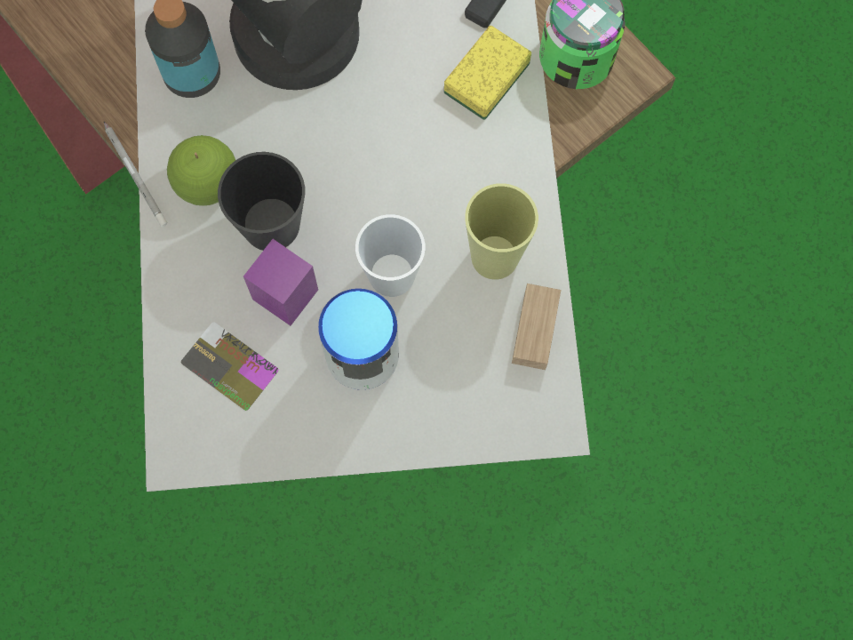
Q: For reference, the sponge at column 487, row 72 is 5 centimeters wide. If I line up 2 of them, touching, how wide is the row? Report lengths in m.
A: 0.1 meters
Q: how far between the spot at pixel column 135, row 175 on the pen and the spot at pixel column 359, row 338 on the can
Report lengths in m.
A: approximately 0.28 meters
